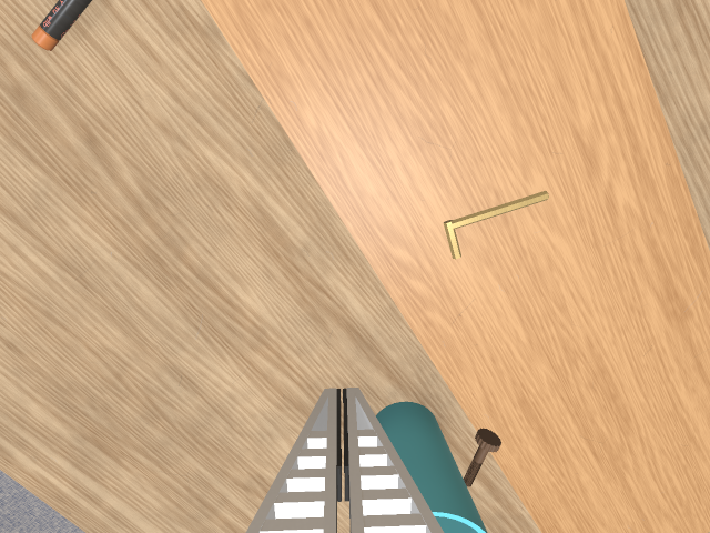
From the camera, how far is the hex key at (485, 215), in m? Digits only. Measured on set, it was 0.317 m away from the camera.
0.317

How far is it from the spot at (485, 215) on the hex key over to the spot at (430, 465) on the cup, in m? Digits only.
0.198

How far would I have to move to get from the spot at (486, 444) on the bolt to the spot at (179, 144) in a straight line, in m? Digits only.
0.375

